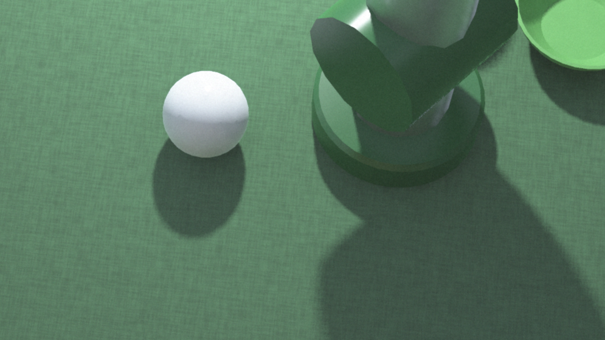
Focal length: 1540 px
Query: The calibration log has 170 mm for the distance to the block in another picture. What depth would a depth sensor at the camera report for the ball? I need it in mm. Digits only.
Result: 1156
